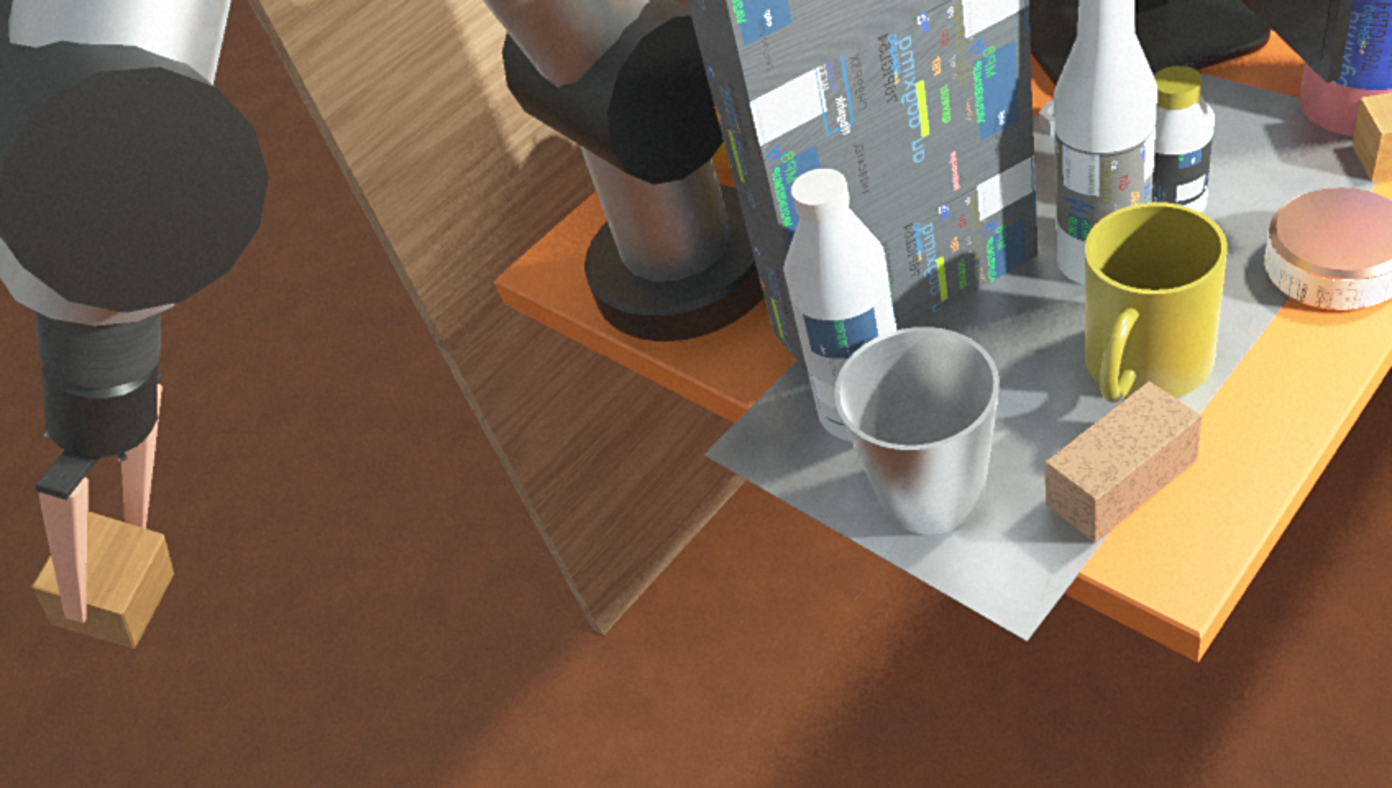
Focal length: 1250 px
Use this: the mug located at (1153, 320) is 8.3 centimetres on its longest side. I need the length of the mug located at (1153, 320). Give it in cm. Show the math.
Physical size ≈ 8.3 cm (given)
Answer: 8.3 cm
